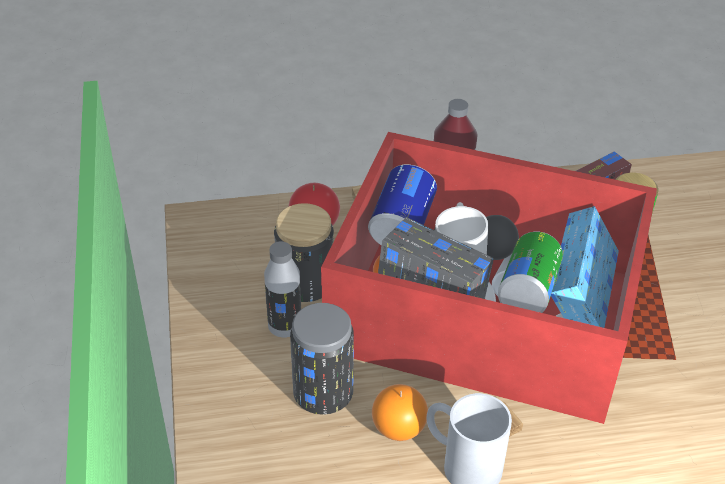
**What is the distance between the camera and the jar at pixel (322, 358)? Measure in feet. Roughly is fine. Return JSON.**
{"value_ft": 4}

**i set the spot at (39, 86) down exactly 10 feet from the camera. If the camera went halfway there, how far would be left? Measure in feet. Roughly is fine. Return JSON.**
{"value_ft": 5}

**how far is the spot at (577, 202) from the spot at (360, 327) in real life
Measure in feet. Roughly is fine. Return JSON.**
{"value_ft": 1}

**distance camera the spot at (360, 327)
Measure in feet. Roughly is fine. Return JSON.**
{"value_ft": 5}

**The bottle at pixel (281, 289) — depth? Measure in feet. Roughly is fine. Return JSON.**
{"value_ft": 5}

